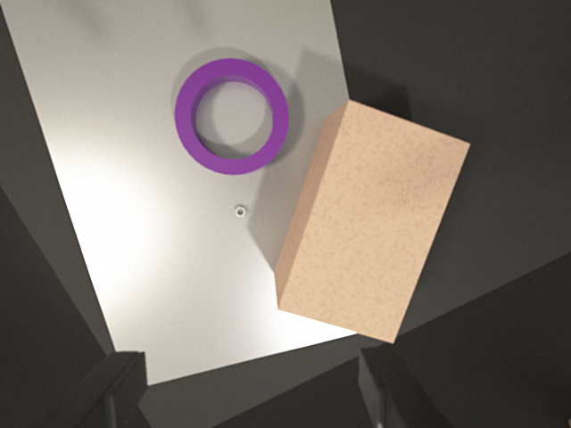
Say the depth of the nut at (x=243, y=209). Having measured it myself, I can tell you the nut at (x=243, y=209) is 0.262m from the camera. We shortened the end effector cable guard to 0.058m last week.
0.262m
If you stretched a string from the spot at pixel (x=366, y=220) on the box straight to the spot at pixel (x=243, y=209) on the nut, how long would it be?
0.102m
